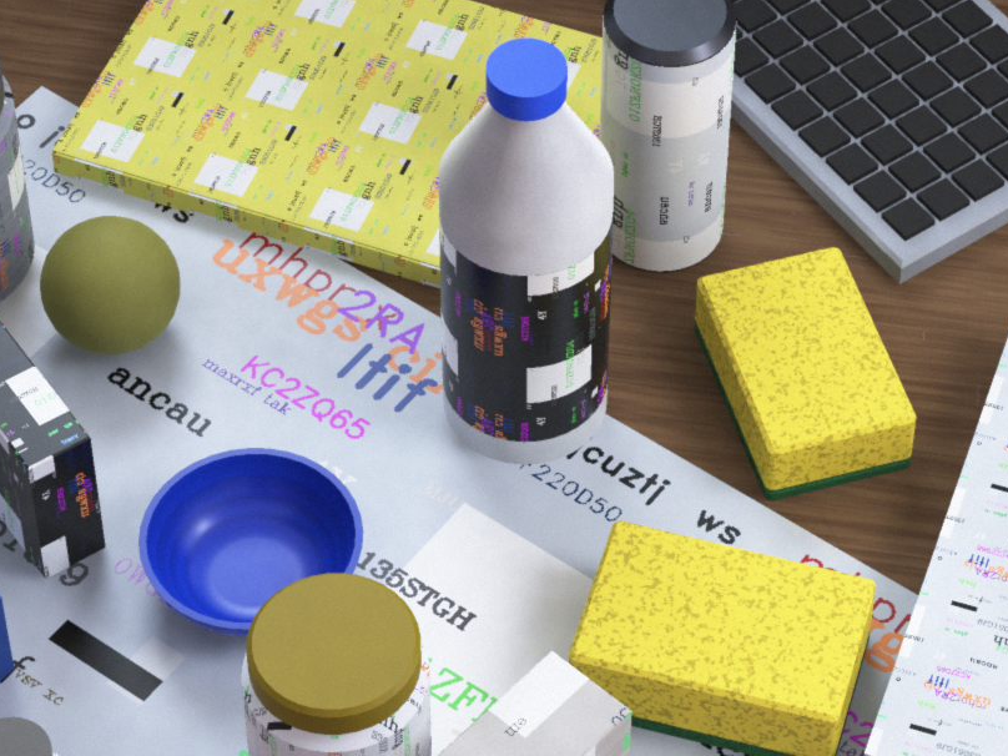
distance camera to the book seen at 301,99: 5.4 feet
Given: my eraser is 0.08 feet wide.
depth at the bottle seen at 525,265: 4.7 feet
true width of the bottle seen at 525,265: 0.2 feet
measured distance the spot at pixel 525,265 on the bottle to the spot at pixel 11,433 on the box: 0.7 feet
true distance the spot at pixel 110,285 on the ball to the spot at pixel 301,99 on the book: 0.5 feet
